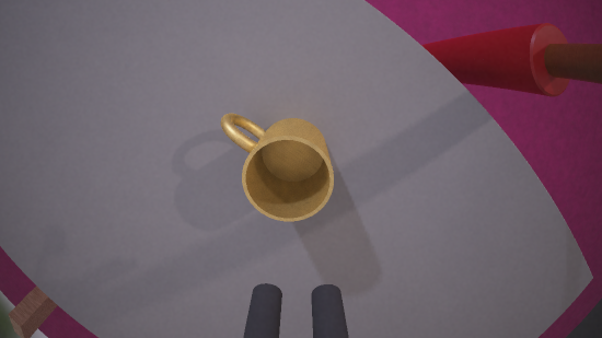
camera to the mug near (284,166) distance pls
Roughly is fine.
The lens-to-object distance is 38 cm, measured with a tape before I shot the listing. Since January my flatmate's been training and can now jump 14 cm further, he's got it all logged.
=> 38 cm
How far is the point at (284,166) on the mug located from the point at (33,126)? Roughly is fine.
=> about 53 cm
